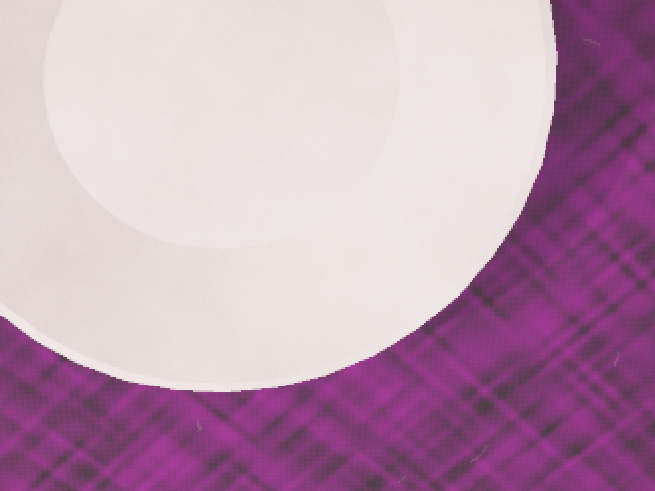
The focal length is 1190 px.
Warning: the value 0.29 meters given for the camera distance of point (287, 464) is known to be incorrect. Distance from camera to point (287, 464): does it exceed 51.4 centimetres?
nope
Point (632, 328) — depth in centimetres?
37.9 centimetres
